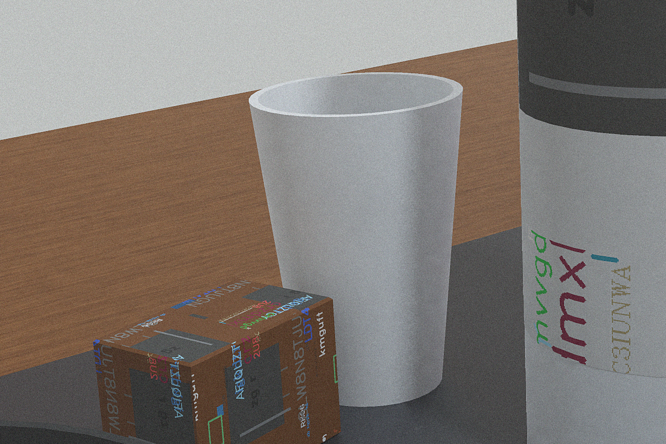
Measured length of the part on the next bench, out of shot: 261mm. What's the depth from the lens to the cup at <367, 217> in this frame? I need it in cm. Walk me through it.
Physical size ≈ 5.7 cm
Opposite edges: (274, 239), (451, 239)
Apparent size = 451 - 274 = 177 px
Focal length ≈ 1510 px
Depth = focal length · physical size / apparent size = 1510 · 5.7 / 177 = 48.6 cm
